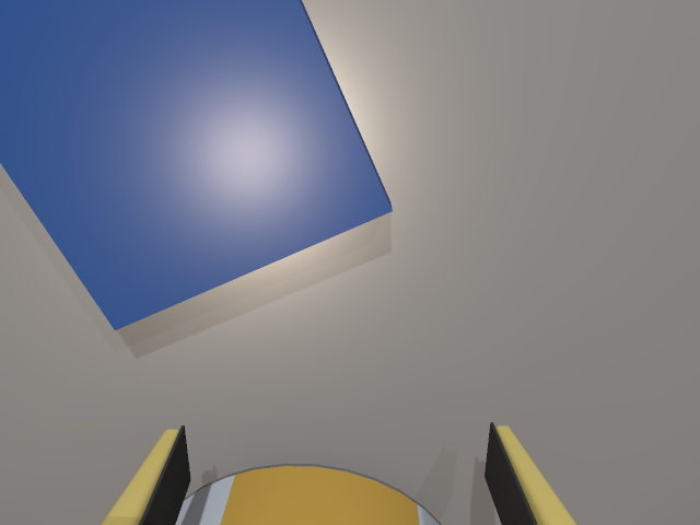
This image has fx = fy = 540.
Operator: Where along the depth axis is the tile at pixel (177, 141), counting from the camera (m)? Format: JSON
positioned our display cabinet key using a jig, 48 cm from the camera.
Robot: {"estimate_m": 0.1}
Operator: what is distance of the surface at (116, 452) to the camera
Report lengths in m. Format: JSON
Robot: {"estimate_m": 0.135}
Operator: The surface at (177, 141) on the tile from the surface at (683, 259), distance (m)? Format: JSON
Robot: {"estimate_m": 0.105}
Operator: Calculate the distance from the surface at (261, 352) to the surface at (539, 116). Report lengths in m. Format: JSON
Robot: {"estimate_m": 0.077}
